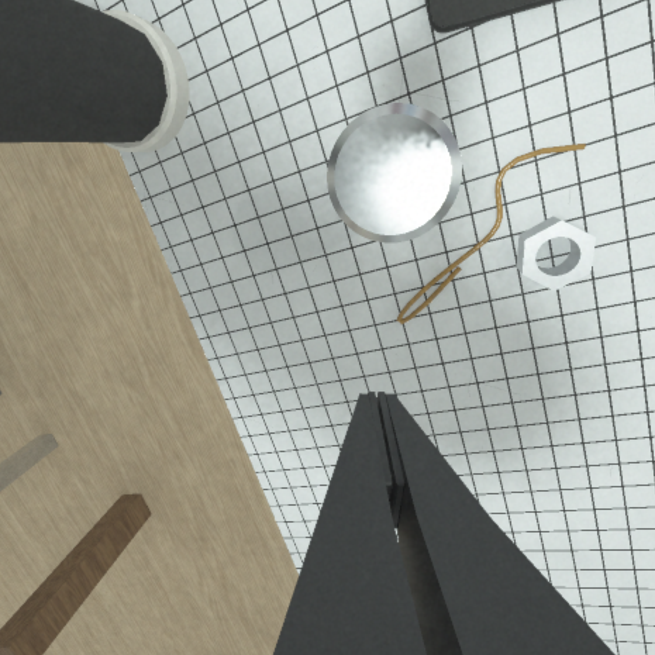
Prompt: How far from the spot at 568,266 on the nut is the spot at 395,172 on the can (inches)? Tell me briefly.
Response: About 6.8 inches.

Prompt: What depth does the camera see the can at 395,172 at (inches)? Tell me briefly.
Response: It's about 6.3 inches away.

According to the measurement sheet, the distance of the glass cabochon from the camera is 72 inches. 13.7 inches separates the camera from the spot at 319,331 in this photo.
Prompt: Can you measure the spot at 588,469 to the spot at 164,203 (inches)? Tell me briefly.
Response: 15.8 inches

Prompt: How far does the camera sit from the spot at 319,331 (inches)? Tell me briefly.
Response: 13.7 inches, as you mentioned.

